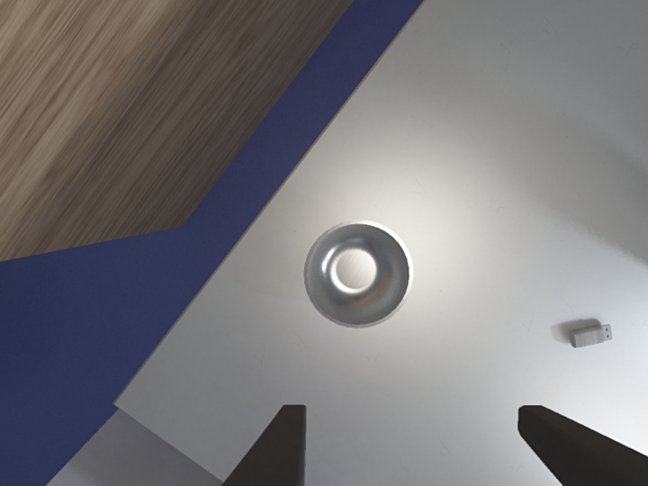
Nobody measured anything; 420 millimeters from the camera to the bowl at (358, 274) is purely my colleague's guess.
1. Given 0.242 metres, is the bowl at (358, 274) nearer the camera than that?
no
